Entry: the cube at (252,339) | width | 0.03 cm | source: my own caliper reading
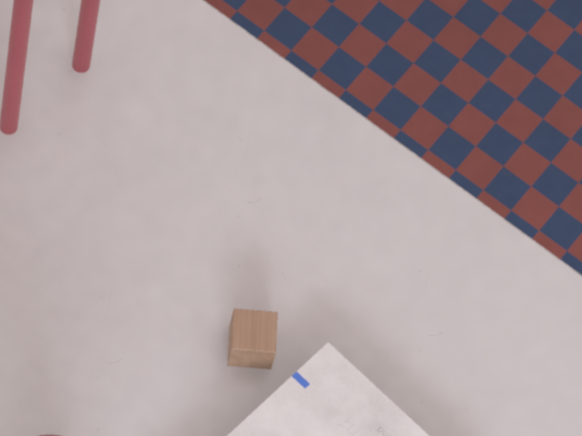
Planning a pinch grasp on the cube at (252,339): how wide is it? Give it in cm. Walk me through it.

0.03 cm can't be right, so I'll go by the picture.
Depth ≈ 271.3 cm
Edges: (229, 337), (276, 340)
Apparent size = √((276 − 229)² + (340 − 337)²) = 47 px
Focal length ≈ 4090 px
True size = depth × apparent size ÷ focal length = 271.3 × 47 ÷ 4090 = 3.1 cm
